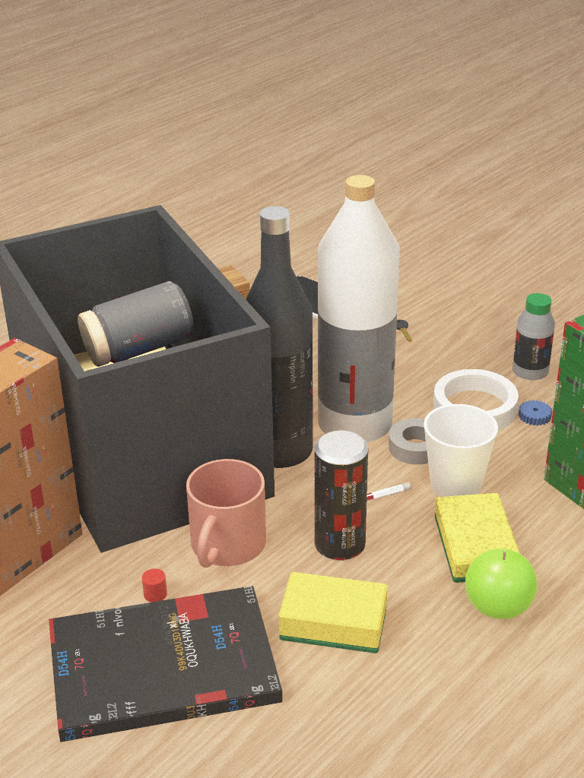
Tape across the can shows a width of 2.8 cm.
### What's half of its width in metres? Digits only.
0.014

